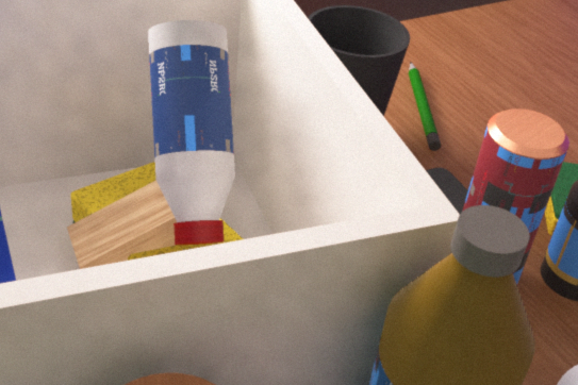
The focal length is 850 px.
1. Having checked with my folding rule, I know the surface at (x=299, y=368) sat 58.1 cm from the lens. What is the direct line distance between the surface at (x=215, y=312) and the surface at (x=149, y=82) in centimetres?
40.6 cm
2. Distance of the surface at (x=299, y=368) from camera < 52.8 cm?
No
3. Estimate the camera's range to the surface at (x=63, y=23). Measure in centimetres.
79.4 cm
